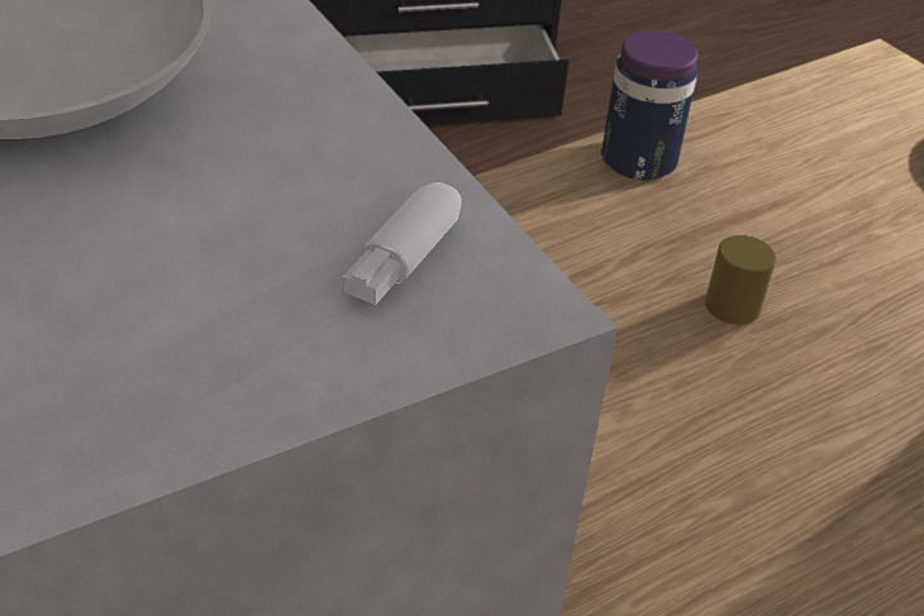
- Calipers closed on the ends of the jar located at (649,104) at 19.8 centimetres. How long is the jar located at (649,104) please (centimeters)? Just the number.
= 19.8
